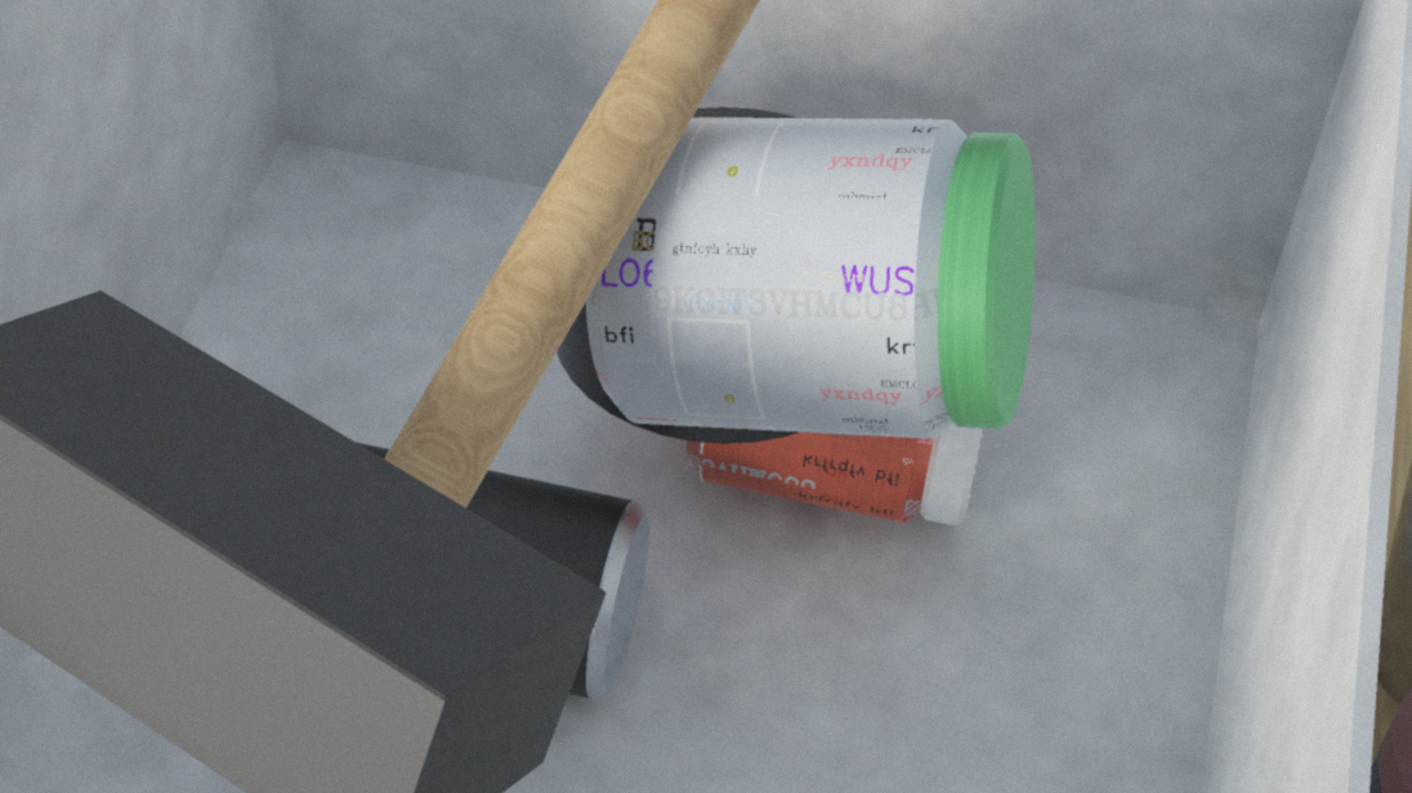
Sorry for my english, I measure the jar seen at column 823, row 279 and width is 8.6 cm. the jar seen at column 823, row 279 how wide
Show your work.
Real size ~ 8.6 cm, as given
Answer: 8.6 cm
